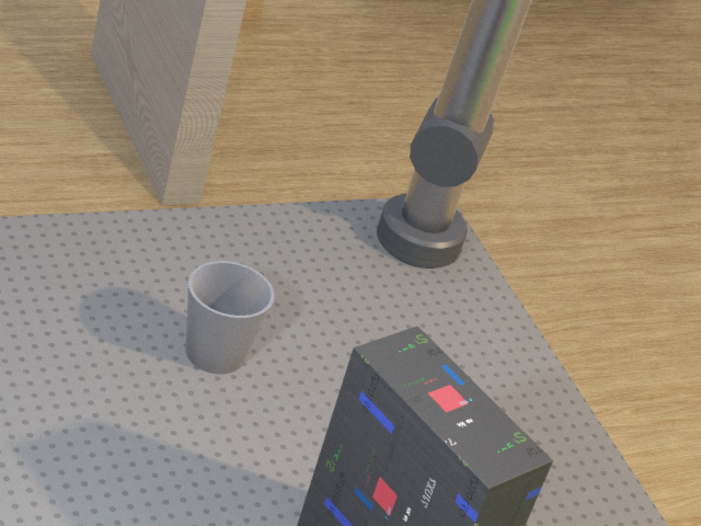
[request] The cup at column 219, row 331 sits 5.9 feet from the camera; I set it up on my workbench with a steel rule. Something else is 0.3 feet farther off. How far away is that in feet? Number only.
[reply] 6.2
